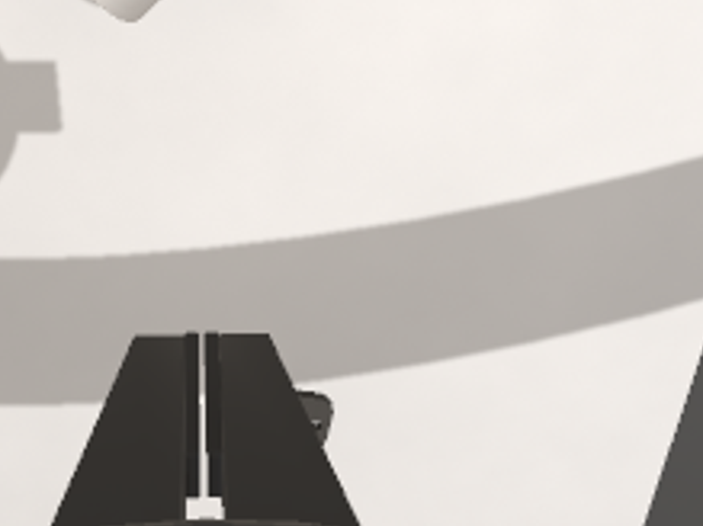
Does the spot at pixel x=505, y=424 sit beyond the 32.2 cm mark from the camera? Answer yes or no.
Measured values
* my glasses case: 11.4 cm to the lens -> Yes.
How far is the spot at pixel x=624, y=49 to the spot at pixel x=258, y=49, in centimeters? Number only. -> 10.6
